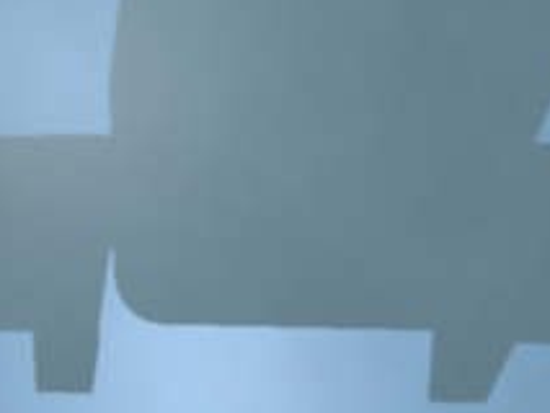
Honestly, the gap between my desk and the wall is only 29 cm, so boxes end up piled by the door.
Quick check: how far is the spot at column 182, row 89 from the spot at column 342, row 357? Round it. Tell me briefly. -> Around 6 cm, point to point.
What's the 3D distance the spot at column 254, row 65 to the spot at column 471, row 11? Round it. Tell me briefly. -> Just about 4 cm.
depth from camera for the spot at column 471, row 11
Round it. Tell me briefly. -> 14 cm.
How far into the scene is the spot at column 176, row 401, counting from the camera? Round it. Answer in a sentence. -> The depth is 15 cm.
